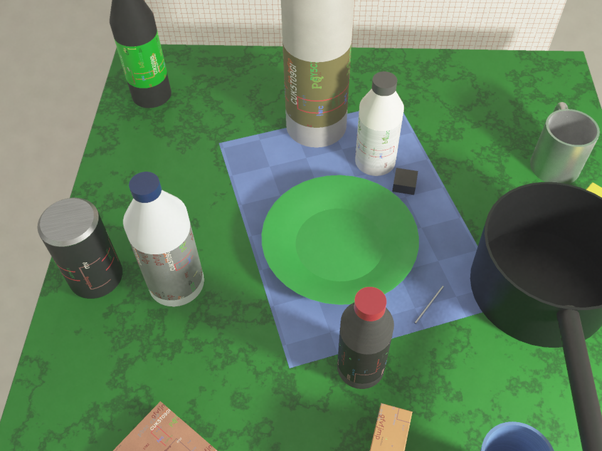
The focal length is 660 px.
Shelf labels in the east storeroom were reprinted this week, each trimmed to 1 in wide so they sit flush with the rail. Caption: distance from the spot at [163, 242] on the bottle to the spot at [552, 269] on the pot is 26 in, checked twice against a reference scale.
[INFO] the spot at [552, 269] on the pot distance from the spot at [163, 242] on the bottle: 26 in
